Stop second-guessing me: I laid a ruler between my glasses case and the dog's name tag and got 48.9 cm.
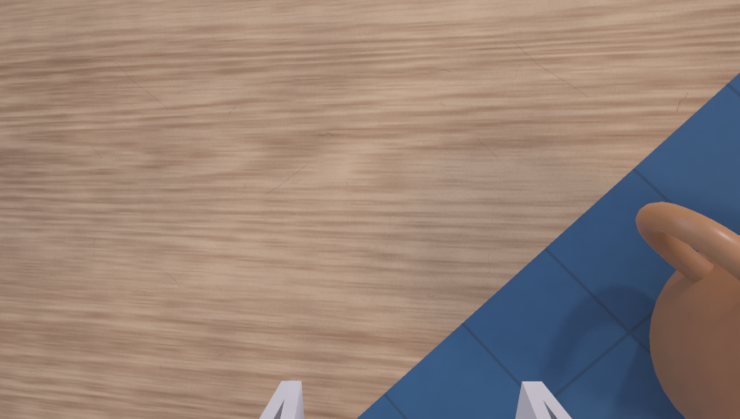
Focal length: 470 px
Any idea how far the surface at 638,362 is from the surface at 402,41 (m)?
about 0.177 meters
